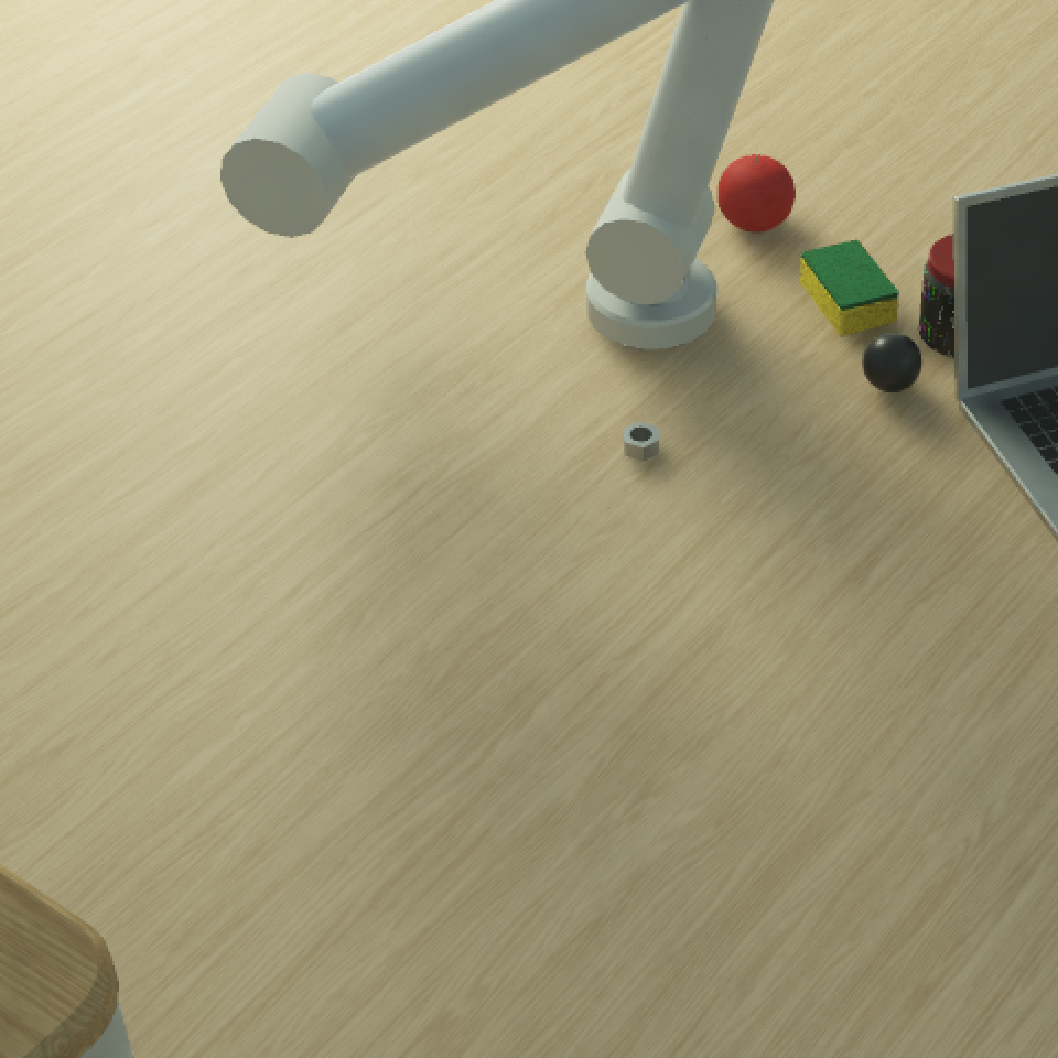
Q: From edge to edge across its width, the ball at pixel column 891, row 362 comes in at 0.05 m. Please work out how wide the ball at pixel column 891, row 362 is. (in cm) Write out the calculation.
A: Actual size = 5.0 cm (given)
There's nothing to calculate: the width is 5.0 cm.
